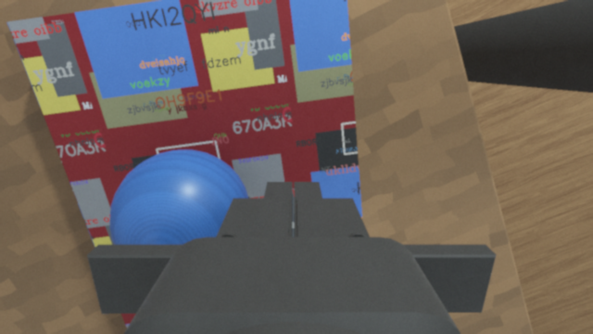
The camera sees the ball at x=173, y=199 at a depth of 0.11 metres.
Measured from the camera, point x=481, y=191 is 0.19 metres away.
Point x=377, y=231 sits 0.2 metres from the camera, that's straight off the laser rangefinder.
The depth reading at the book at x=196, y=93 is 0.15 metres.
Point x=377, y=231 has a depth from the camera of 0.2 metres.
